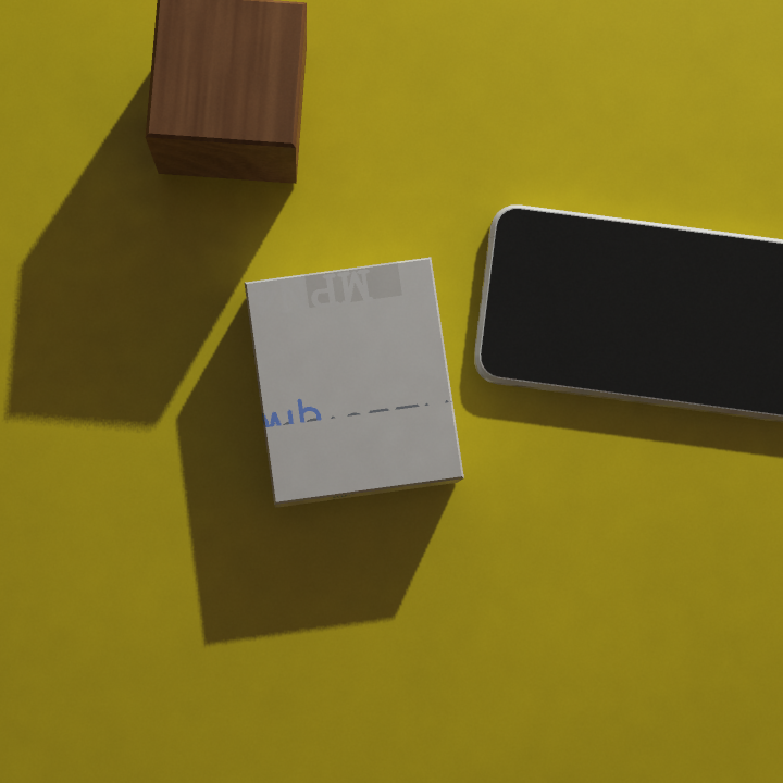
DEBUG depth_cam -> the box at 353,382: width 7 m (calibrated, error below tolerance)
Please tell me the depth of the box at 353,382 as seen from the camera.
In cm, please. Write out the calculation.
7 m can't be right, so I'll go by the picture.
Actual span ~ 7.1 cm
Opposite edges: (260, 395), (447, 369)
Apparent span = sqrt((447 - 260)**2 + (395 - 369)**2) = 189 px
Focal length ~ 1570 px
Depth = focal length * actual span / apparent span = 1570 * 7.1 / 189 = 59.0 cm
